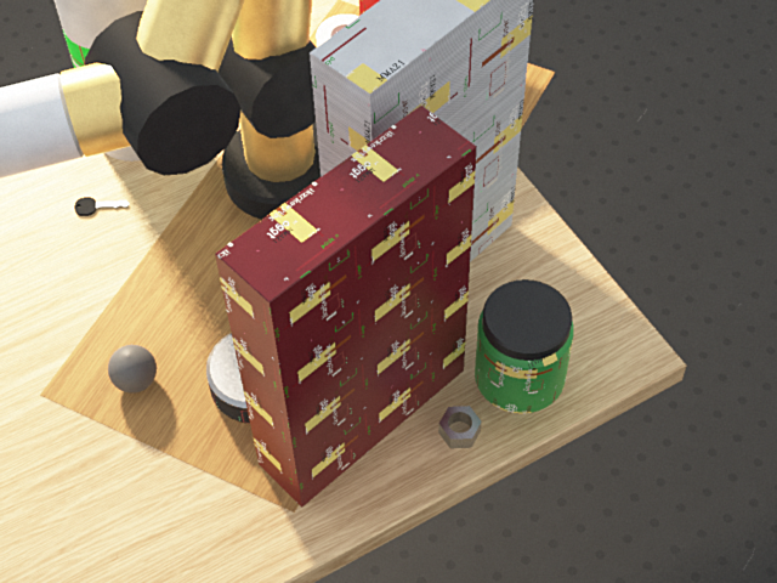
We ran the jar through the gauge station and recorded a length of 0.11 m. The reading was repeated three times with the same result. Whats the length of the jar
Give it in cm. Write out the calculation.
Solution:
Physical size ≈ 11.0 cm (from the question)
So the length is 11.0 cm.
